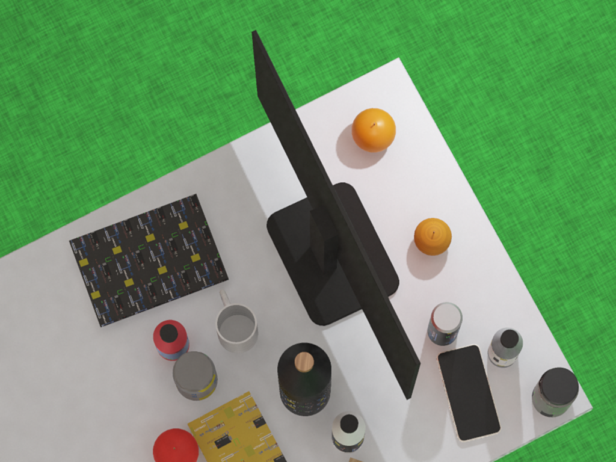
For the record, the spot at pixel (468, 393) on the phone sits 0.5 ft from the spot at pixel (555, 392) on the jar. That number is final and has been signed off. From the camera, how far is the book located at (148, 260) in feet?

The depth is 10.2 ft.

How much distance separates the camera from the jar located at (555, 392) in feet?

The depth is 9.7 ft.

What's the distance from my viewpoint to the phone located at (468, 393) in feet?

The depth is 10.1 ft.

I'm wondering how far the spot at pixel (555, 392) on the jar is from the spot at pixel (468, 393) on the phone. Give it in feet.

It comes to 0.5 ft.

